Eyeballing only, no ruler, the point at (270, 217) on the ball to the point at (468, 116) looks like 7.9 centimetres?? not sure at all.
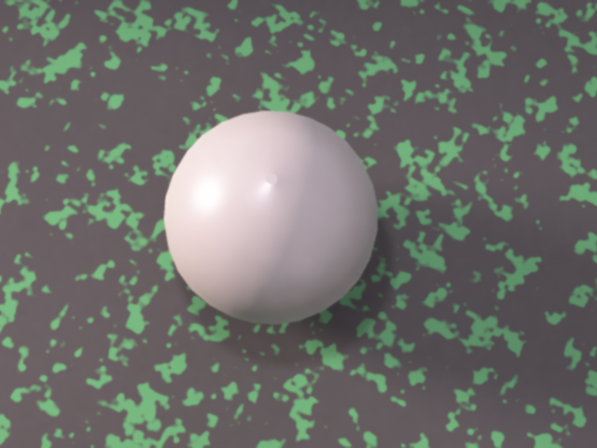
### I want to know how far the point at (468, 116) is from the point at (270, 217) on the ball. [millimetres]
Roughly 122 millimetres in a straight line.

